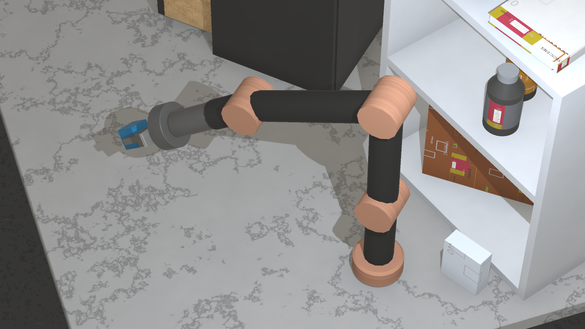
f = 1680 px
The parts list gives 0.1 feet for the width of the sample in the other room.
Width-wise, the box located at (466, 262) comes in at 0.3 feet.
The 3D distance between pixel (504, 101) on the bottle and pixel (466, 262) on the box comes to 0.9 feet.
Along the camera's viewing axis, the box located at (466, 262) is 8.2 feet out.
